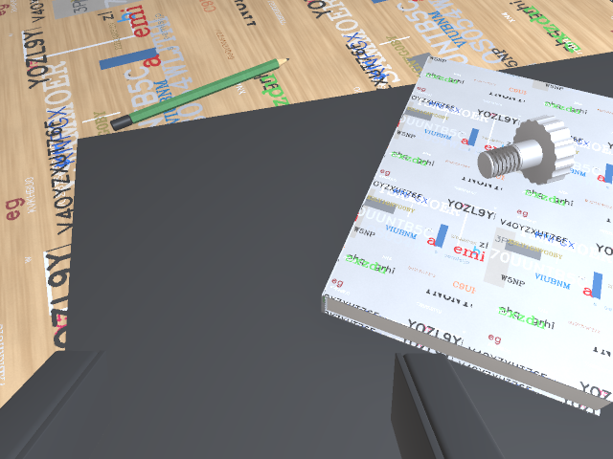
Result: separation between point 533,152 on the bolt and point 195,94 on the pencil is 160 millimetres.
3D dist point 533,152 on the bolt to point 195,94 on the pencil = 160 millimetres
